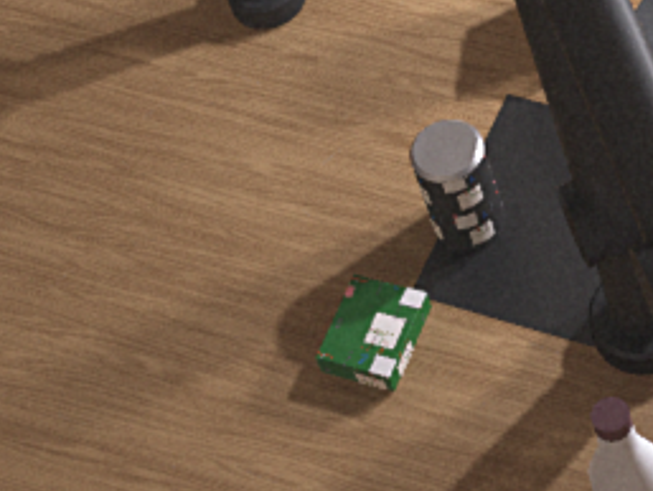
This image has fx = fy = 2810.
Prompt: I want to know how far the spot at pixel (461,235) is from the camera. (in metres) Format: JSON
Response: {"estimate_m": 2.51}

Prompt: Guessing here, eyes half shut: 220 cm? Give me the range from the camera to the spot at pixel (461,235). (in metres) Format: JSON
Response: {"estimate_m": 2.51}

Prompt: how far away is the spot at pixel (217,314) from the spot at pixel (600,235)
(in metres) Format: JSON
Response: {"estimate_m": 0.45}

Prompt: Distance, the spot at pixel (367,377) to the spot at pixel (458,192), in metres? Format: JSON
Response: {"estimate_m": 0.18}

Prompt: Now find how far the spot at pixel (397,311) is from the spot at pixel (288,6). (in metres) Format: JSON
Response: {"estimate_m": 0.37}

